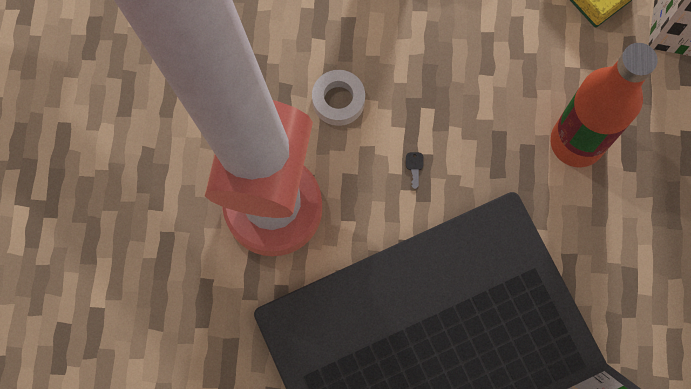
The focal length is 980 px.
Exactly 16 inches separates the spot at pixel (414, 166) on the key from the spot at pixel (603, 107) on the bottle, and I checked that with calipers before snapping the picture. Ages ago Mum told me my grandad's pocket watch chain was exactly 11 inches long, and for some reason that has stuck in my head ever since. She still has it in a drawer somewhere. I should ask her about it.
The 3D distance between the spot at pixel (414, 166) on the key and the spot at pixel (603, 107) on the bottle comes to 16 inches.
